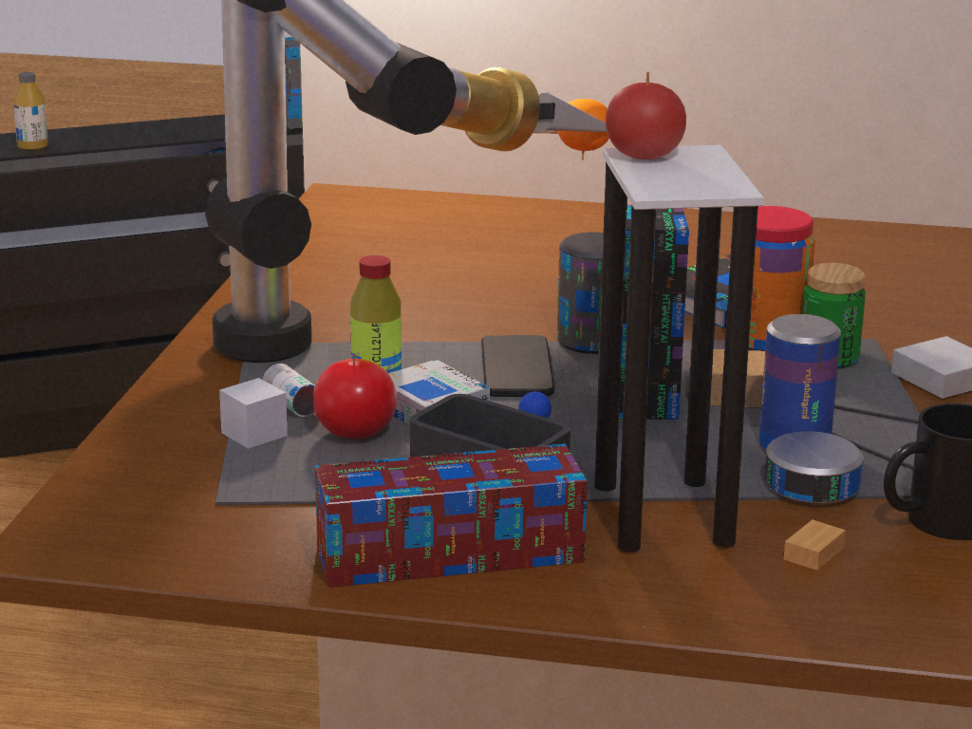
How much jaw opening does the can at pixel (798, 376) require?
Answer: 0.06 m
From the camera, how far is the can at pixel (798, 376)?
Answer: 1.73 m
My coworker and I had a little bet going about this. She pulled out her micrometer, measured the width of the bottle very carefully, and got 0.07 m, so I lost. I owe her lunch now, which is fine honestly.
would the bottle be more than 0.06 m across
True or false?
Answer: true
